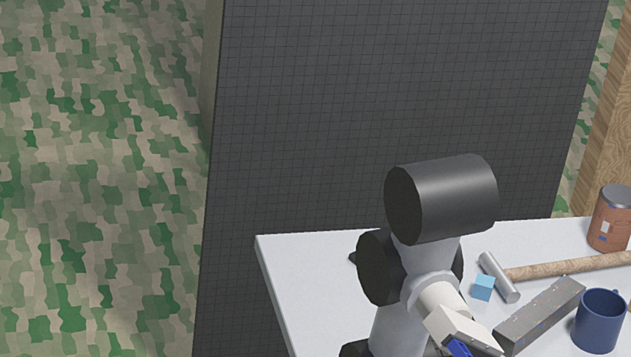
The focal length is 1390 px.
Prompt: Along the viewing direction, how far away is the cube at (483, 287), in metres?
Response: 2.31 m

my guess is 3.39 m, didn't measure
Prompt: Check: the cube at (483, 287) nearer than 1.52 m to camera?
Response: no

